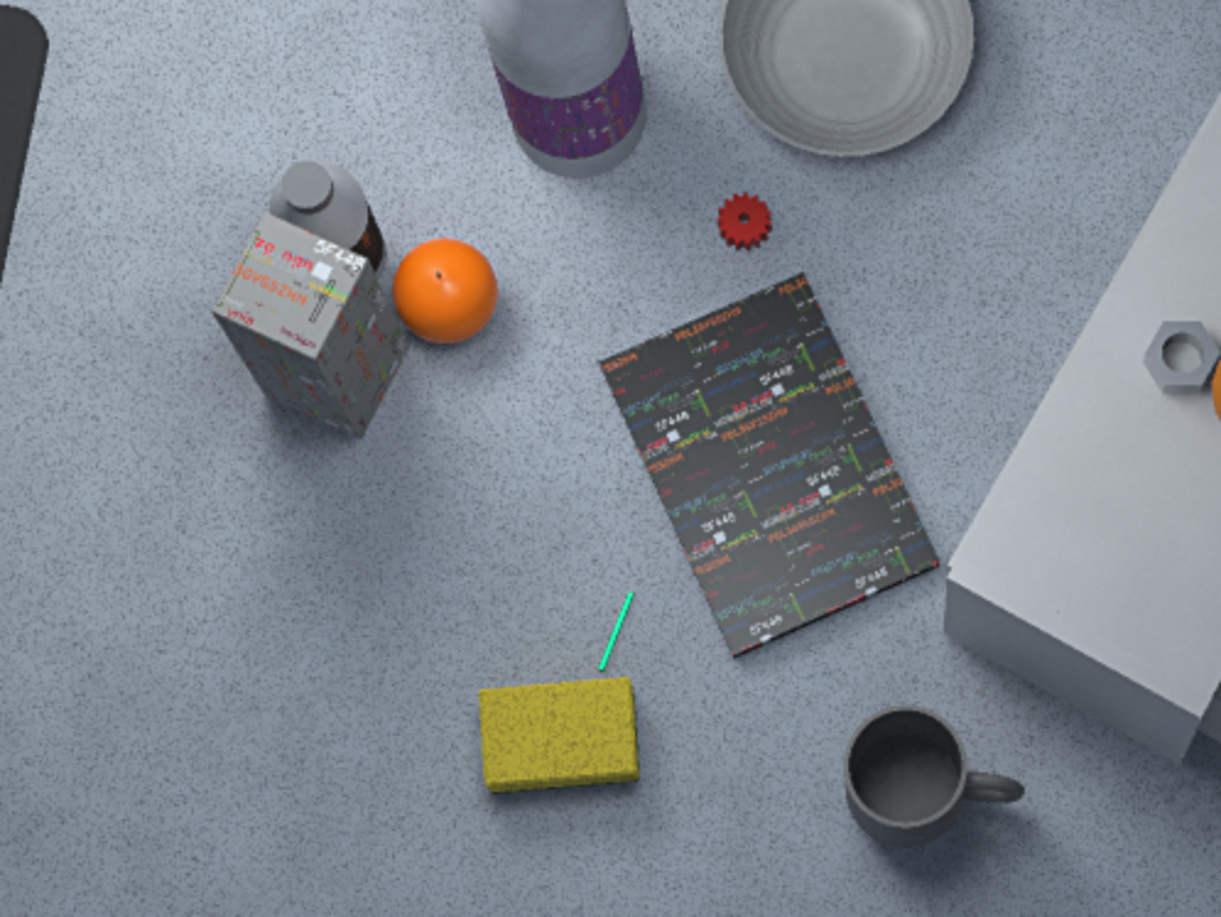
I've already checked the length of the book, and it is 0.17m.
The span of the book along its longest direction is 0.17m.
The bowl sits 1.96m from the camera.
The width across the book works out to 0.11m.
